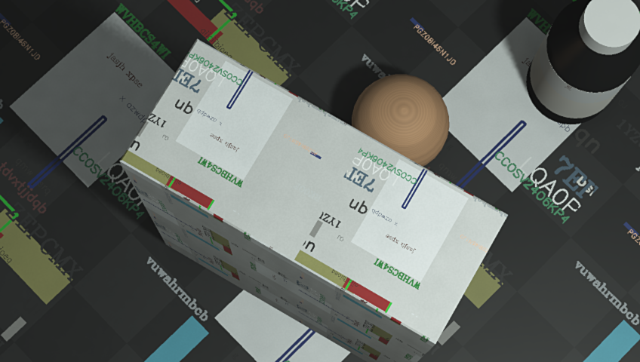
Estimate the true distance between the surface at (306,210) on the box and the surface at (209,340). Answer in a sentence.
Measured in 3D, the distance from the surface at (306,210) on the box to the surface at (209,340) is 22.6 cm.
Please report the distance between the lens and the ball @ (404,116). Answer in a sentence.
The ball @ (404,116) is at a depth of 76.1 cm.
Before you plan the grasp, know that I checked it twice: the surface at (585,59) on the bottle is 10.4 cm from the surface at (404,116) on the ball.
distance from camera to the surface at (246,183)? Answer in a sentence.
The depth of the surface at (246,183) is 58.6 cm.
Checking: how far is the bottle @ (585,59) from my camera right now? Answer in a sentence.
The depth of the bottle @ (585,59) is 72.9 cm.
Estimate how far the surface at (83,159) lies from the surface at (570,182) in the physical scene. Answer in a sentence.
Going straight from the surface at (570,182) to the surface at (83,159) covers 29 cm.
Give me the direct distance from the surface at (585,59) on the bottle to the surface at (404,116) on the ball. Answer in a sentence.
Measured point to point, the surface at (585,59) on the bottle and the surface at (404,116) on the ball are 10.4 cm apart.
